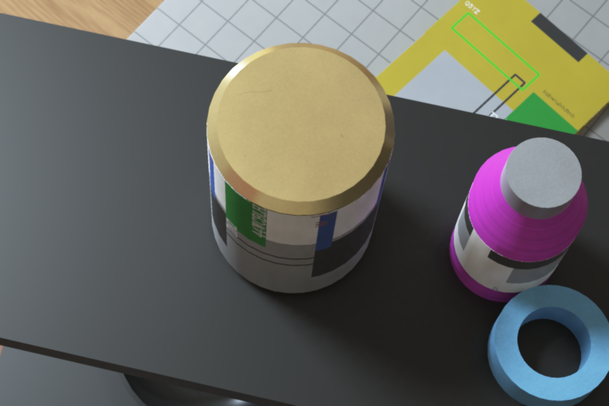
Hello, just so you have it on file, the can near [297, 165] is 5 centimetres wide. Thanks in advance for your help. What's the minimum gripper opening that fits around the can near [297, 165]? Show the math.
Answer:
Real span ~ 5.0 cm (as stated)
No estimate is needed, so the answer is 5.0 cm.
